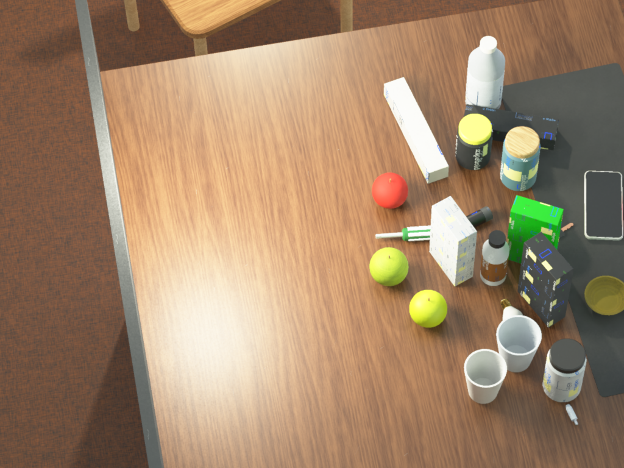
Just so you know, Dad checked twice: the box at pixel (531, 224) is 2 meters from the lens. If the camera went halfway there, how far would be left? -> 1 meter
